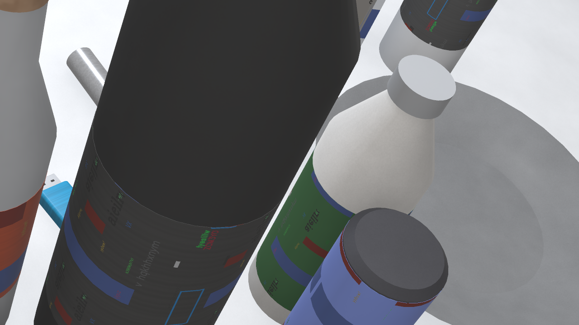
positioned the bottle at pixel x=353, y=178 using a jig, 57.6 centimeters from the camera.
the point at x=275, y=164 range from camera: 44.9 centimeters
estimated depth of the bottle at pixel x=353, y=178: 57.6 centimeters
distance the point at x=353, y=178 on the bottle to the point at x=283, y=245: 9 centimeters
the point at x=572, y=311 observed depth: 75.5 centimeters
